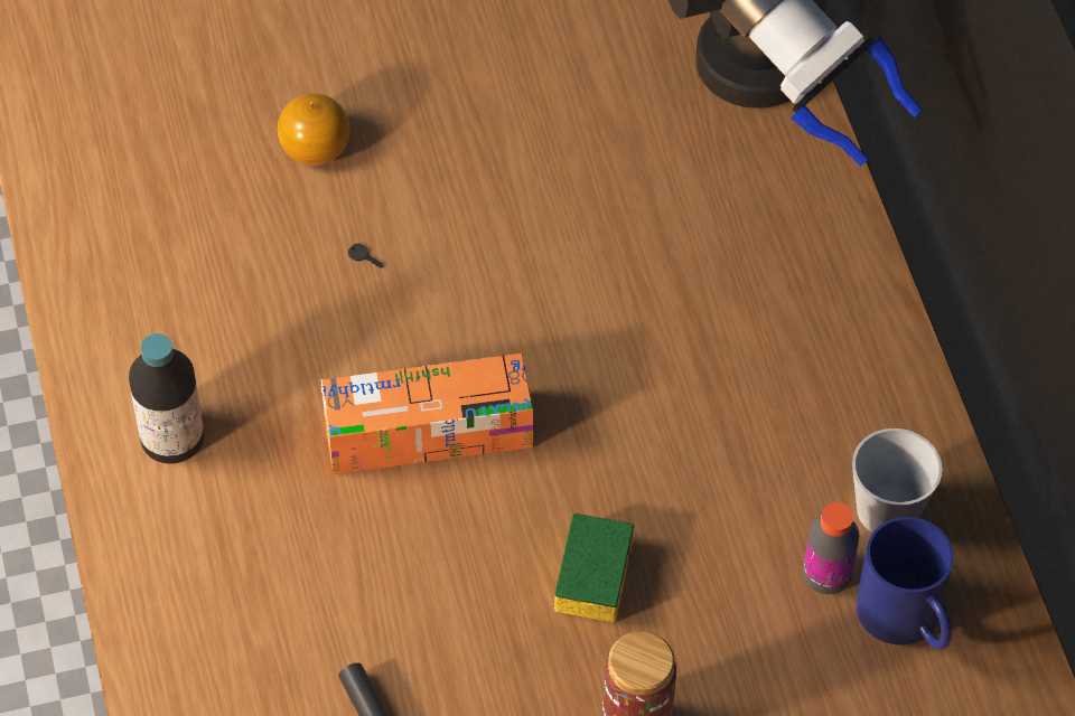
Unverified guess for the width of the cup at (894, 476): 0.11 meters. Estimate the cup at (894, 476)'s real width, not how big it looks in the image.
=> approximately 0.09 meters
